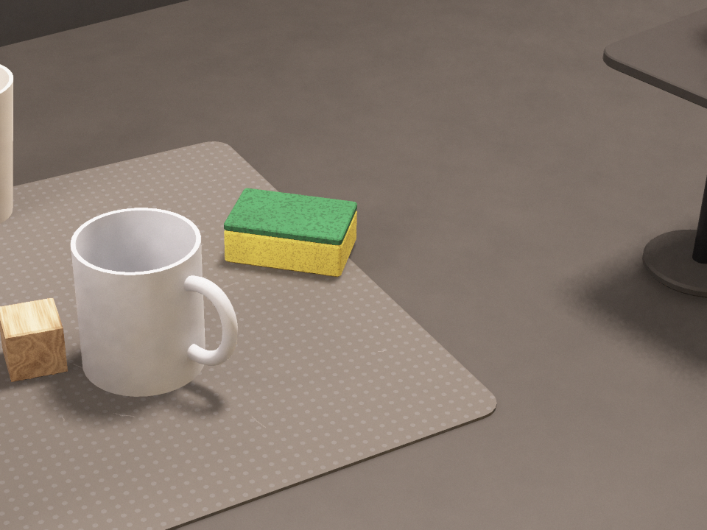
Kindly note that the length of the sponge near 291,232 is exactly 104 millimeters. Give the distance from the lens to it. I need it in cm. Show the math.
Actual size = 10.4 cm (given)
Opposite edges: (224, 223), (355, 240)
Size in pixels = sqrt((355 - 224)^2 + (240 - 223)^2) = 132 px
Focal length ≈ 1410 px
Distance = focal length * actual size / size in pixels = 1410 * 10.4 / 132 = 111.1 cm
